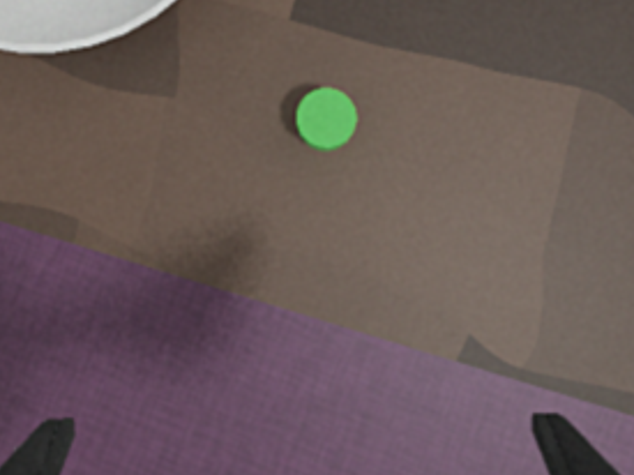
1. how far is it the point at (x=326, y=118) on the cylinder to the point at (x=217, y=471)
around 6.1 in
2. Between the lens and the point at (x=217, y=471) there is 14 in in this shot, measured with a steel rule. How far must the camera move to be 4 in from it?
10 in
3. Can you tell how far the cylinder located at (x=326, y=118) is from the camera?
around 13 in
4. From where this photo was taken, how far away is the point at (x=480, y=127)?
around 13.9 in
